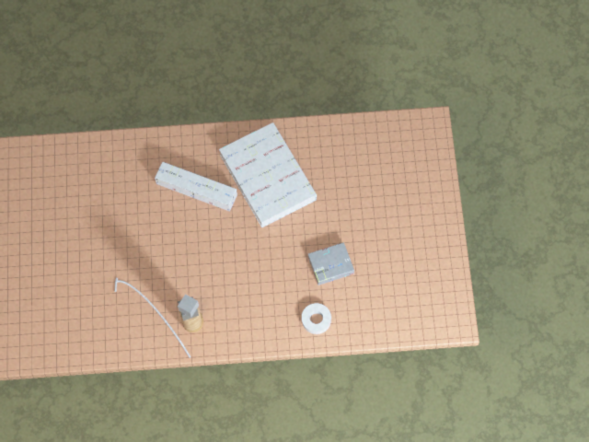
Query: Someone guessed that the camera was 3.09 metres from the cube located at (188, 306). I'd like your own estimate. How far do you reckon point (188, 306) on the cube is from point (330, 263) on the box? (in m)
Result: 0.38 metres
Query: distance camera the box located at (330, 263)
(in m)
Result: 3.17 metres
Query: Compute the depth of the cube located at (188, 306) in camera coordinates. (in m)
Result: 2.99 metres
